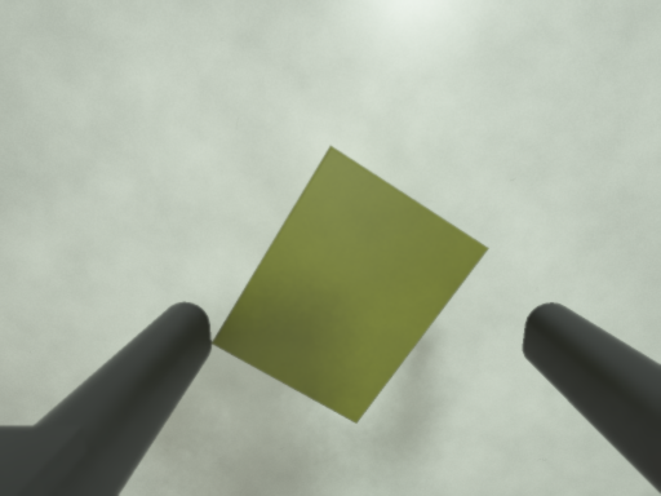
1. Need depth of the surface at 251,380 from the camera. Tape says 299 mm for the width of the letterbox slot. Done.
approx. 205 mm
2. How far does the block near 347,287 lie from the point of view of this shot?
approx. 109 mm
